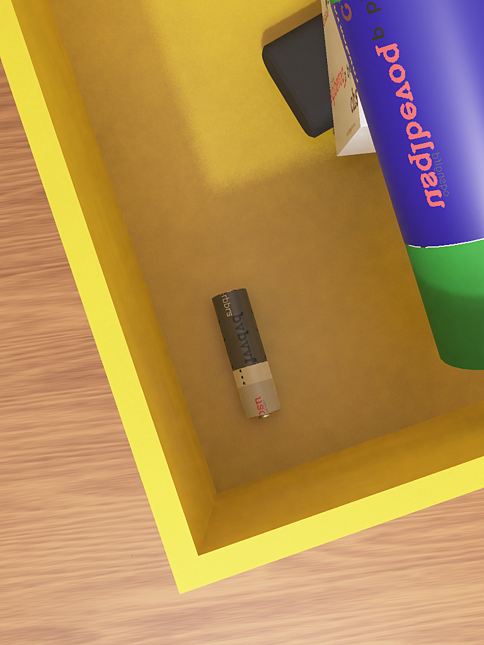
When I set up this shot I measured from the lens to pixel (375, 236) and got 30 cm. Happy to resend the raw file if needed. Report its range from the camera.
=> 30 cm.
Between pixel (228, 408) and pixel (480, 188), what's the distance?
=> Roughly 11.7 cm.
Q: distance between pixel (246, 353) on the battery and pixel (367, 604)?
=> Roughly 8.1 cm.
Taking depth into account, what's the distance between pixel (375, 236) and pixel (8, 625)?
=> Roughly 15.6 cm.
